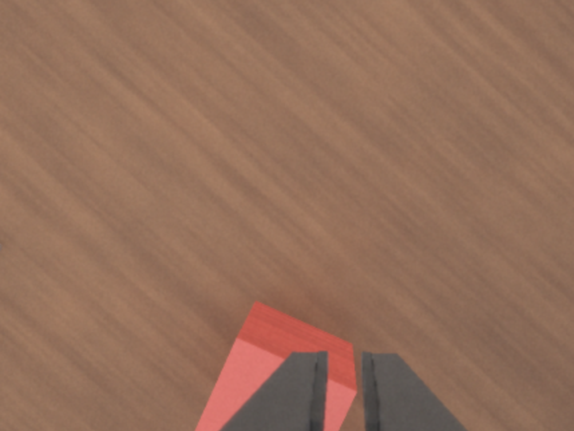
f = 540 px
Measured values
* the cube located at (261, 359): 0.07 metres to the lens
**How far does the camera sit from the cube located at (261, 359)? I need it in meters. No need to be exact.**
0.07 metres

